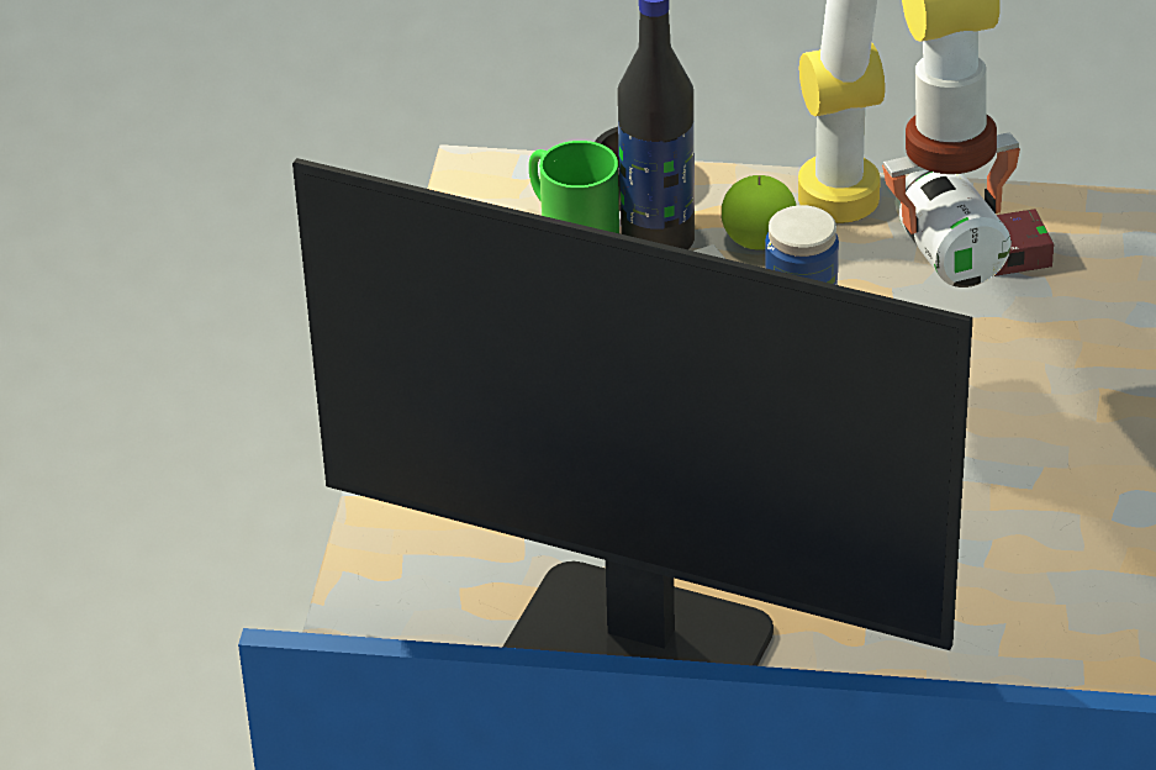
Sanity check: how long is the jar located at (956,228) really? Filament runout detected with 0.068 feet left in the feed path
0.4 feet
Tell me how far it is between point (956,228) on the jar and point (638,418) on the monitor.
1.4 feet
